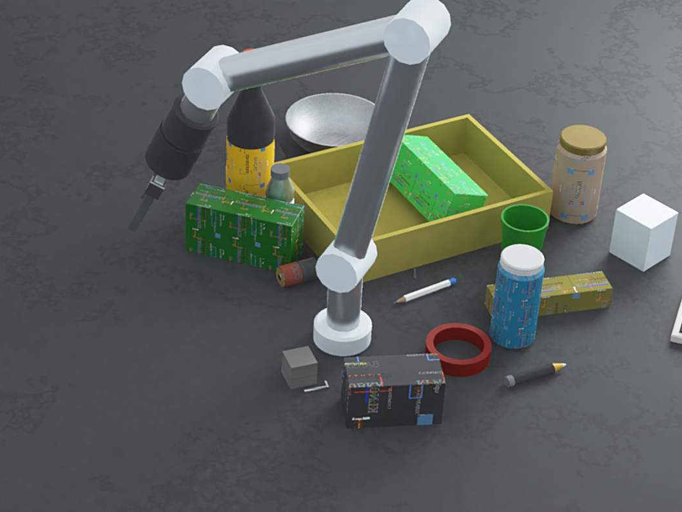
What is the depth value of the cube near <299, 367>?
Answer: 245 cm
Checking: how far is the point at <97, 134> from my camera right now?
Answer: 300 cm
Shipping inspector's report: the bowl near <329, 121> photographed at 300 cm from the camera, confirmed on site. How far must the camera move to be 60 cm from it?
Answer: 240 cm
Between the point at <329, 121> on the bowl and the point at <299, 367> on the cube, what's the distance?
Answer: 70 cm
